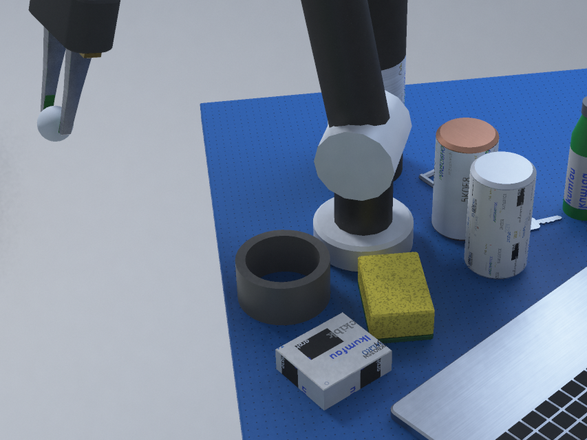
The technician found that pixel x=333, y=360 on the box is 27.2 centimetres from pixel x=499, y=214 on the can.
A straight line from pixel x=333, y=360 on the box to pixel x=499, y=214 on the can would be 27.2 centimetres long.
